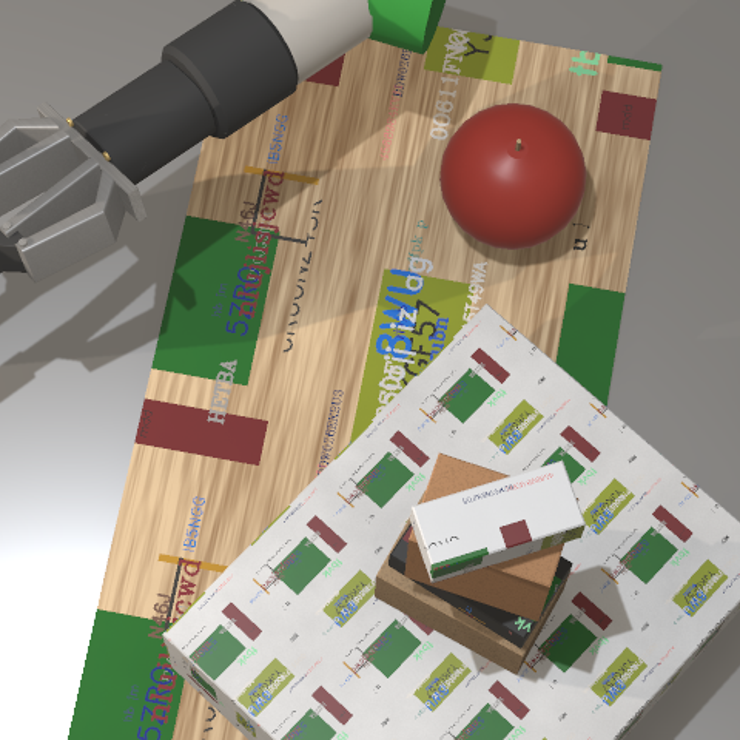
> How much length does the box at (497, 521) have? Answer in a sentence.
The span of the box at (497, 521) along its longest direction is 2.8 inches.
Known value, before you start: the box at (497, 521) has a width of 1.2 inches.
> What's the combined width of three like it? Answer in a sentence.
Going by the figure you gave, it's 3.6 inches.
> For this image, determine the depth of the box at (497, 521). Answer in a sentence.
The camera depth at the box at (497, 521) is 38.1 inches.
